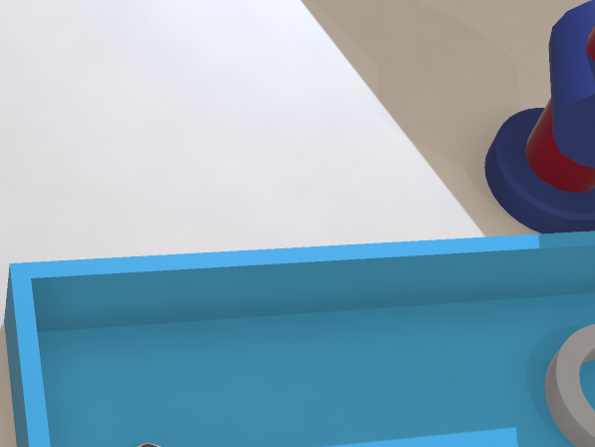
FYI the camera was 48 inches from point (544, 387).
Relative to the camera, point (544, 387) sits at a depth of 48 inches.
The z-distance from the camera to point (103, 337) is 45.2 inches.
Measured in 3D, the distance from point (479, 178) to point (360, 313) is 8.8 inches.
